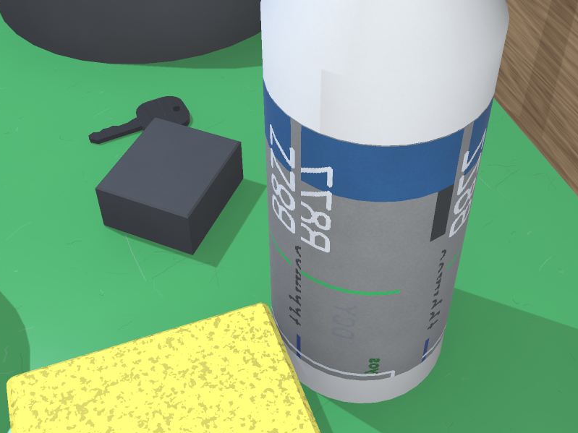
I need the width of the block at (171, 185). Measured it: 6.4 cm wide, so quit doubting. 6.4 cm
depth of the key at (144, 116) 49.4 cm
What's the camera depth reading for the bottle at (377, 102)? 23.8 cm
